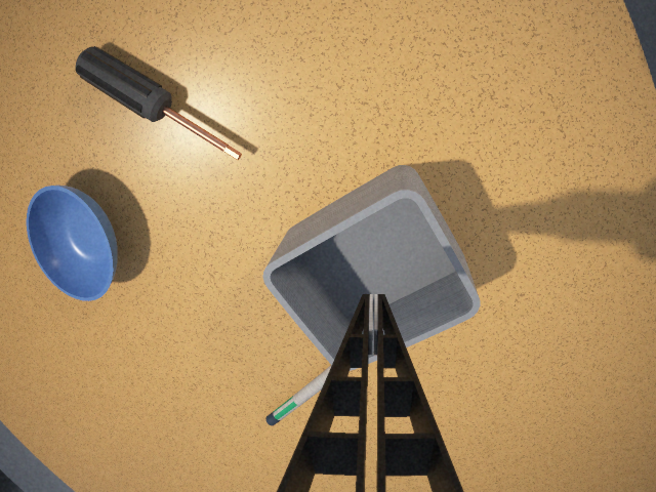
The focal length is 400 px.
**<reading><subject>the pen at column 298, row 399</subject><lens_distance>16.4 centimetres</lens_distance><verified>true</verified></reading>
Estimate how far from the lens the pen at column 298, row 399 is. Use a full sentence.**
Relative to the camera, the pen at column 298, row 399 sits at a depth of 16.4 centimetres.

